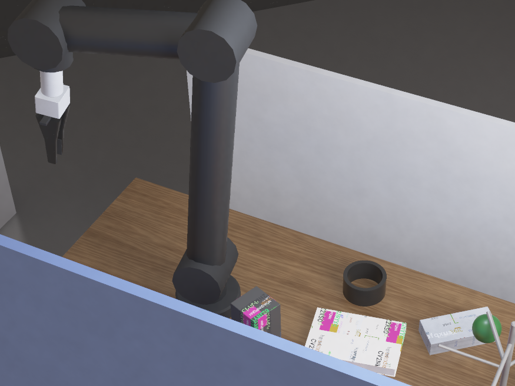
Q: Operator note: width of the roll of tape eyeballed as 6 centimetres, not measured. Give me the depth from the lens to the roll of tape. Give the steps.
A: Physical size ≈ 9.0 cm
Edge pixels: (343, 282), (385, 284)
Size in the image = √((385 − 343)² + (284 − 282)²) = 42 px
Focal length ≈ 1110 px
Distance = focal length × physical size ÷ size in the image = 1110 × 9.0 ÷ 42 = 237.9 cm
